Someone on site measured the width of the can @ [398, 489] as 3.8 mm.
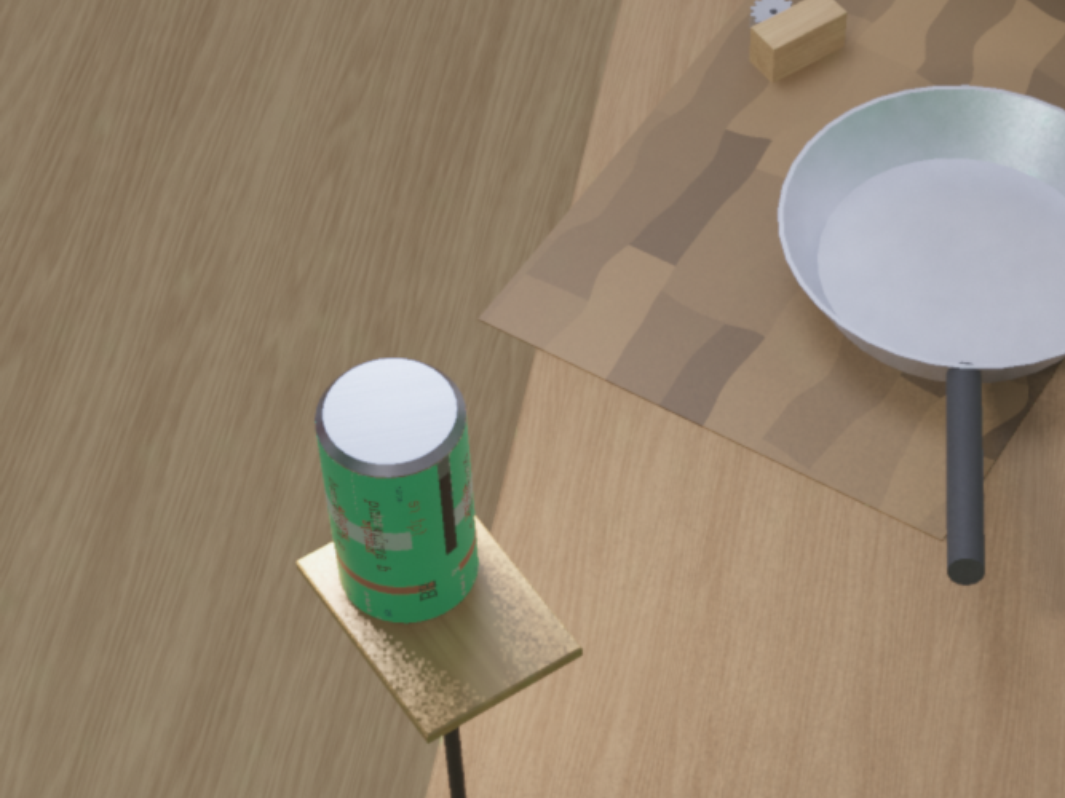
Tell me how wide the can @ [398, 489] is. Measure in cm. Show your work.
3.8 mm can't be right, so I'll go by the picture.
Depth ≈ 122.5 cm
Opposite edges: (327, 498), (471, 483)
Span in pixels = √((471 - 327)² + (498 - 483)²) = 145 px
Focal length ≈ 2770 px
Physical span = depth · span in pixels / focal length = 122.5 · 145 / 2770 = 6.4 cm
